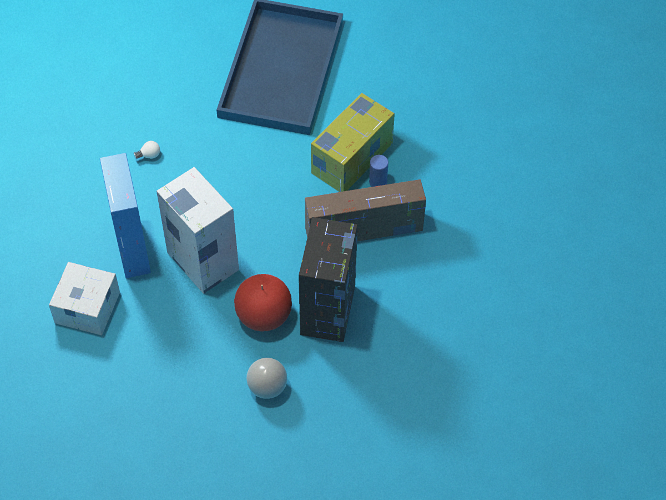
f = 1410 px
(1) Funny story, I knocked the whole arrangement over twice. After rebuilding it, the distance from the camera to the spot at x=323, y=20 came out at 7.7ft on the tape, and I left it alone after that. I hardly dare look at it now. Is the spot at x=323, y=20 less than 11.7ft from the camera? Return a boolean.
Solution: true
